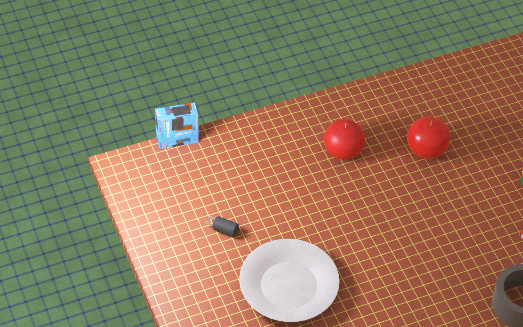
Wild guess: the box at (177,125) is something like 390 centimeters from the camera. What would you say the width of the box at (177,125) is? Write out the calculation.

Depth ≈ 251.8 cm
Endpoints: (155, 129), (198, 122)
Size in pixels = √((198 - 155)² + (129 - 122)²) = 44 px
Focal length ≈ 1400 px
Physical size = depth · size in pixels / focal length = 251.8 · 44 / 1400 = 7.9 cm
